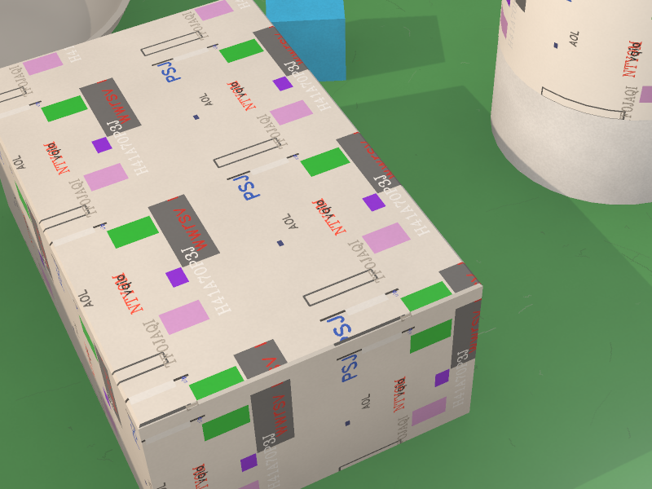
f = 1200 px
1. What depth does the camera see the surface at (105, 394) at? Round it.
Looks like 14 in.
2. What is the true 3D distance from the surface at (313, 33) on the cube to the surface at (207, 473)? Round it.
roughly 8 in
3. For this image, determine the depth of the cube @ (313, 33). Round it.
Estimated at 18 in.
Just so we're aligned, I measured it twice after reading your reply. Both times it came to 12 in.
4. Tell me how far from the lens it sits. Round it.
12 in from the camera.
